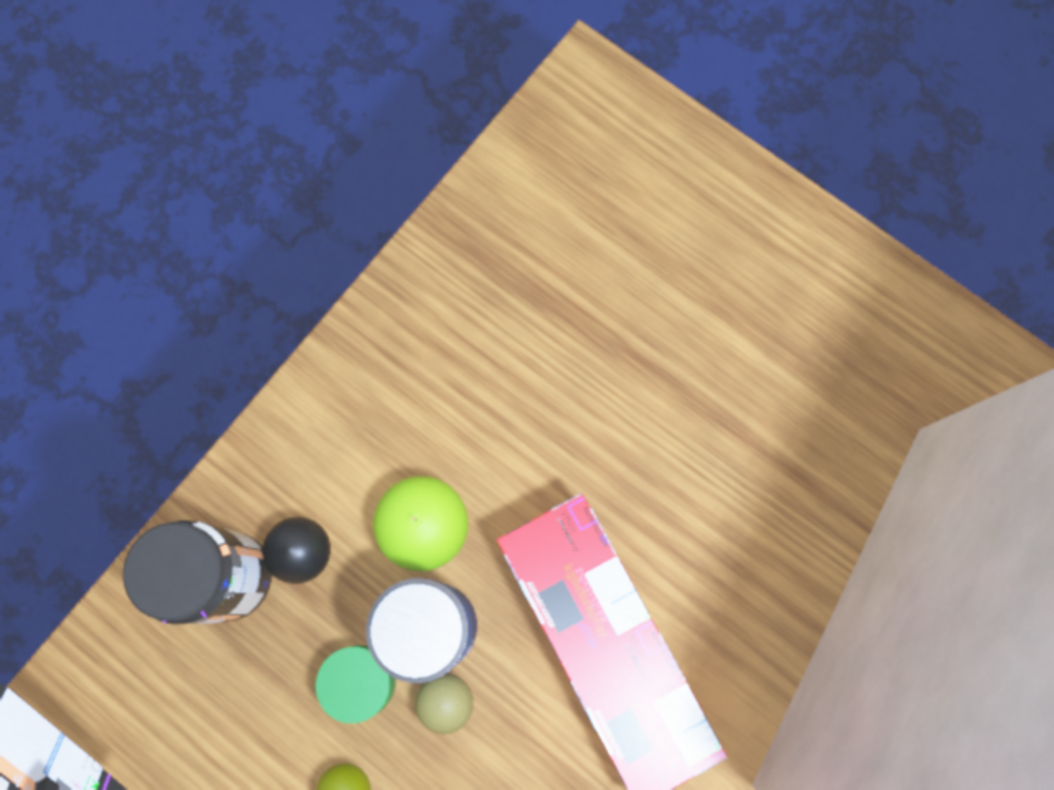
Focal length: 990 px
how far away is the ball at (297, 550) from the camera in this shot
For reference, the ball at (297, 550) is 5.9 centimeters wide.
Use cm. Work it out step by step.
True size ≈ 5.9 cm (from the question)
Edge pixels: (262, 550), (330, 550)
Size in the image = 330 − 262 = 68 px
Distance = focal length × true size ÷ size in the image = 990 × 5.9 ÷ 68 = 85.9 cm
